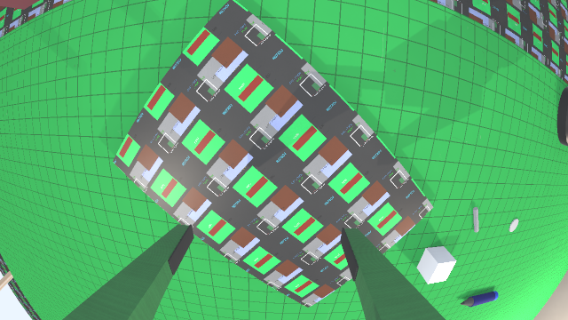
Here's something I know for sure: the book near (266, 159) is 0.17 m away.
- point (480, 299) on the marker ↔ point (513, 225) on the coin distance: 0.13 m
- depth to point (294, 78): 0.15 m
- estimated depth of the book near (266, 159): 0.17 m
